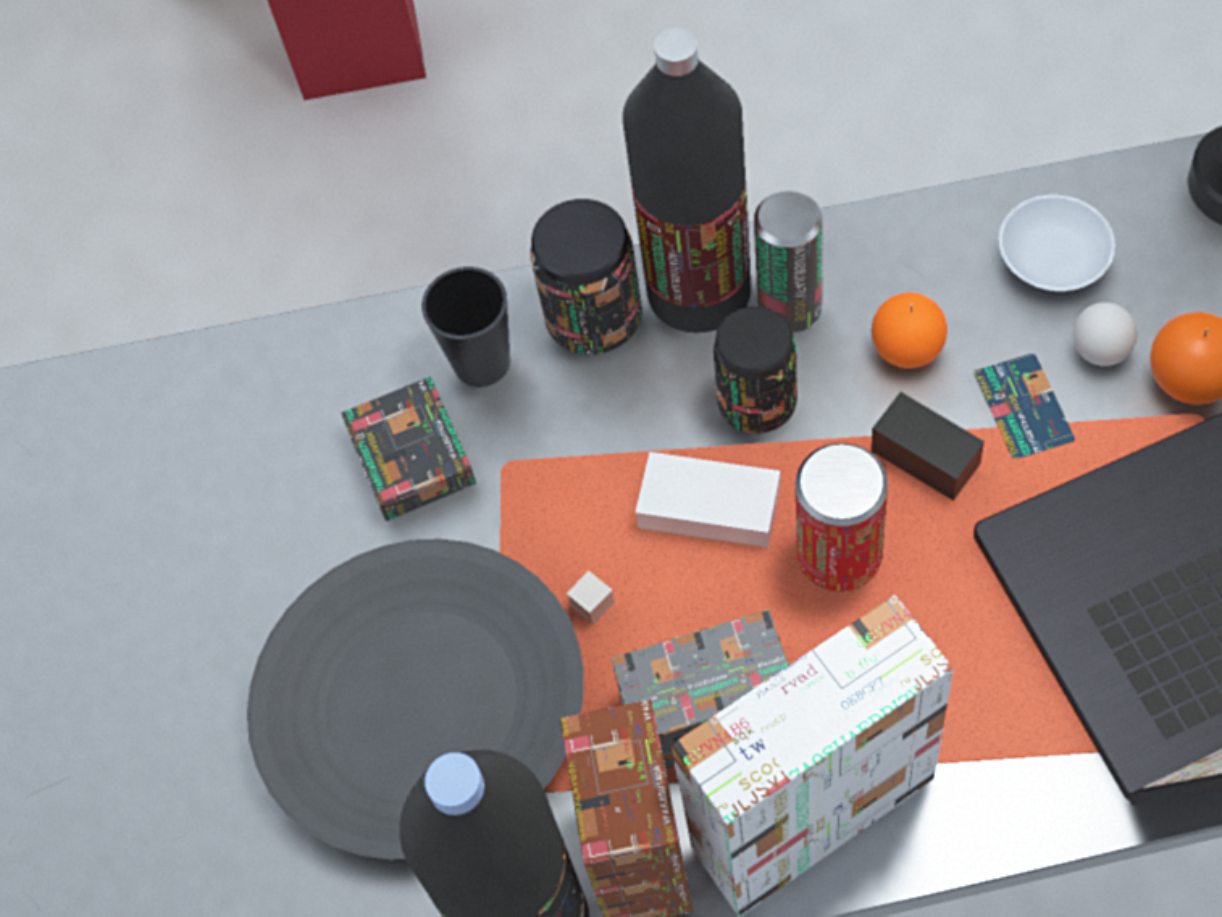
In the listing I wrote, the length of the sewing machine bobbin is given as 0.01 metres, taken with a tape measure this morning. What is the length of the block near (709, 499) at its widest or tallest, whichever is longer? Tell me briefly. The true length of the block near (709, 499), not its pixel size, is 0.1 metres.
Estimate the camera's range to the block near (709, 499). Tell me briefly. The depth of the block near (709, 499) is 1.44 metres.
